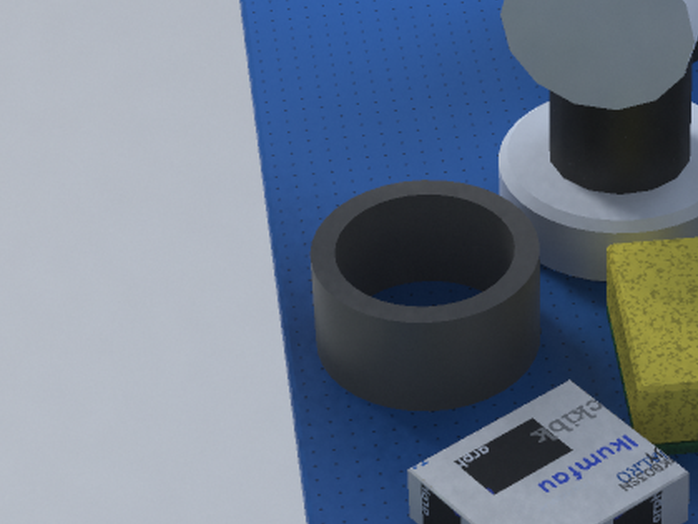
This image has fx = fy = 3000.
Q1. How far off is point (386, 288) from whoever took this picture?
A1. 132 cm

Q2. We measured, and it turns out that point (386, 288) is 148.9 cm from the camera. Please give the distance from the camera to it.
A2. 148.9 cm

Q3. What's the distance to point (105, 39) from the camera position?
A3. 338.5 cm

